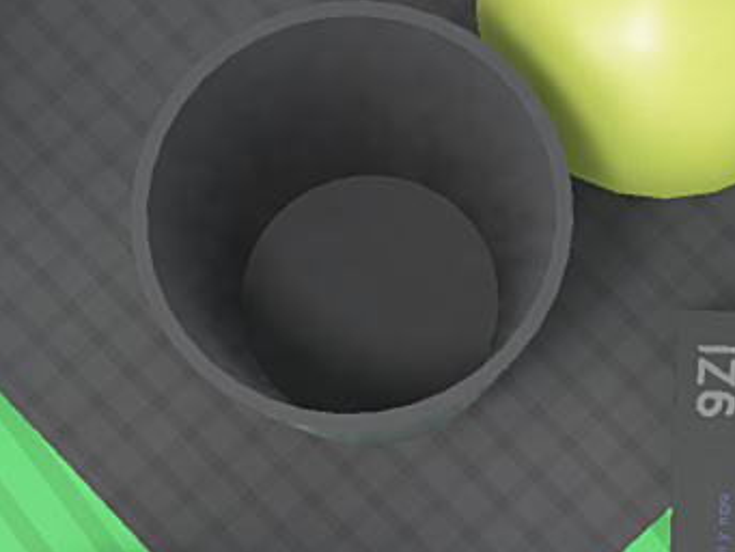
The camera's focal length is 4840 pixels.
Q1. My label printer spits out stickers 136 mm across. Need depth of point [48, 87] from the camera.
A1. 977 mm

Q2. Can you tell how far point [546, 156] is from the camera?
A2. 893 mm

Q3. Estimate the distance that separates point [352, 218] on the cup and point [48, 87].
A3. 68 mm

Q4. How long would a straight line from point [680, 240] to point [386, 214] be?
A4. 59 mm

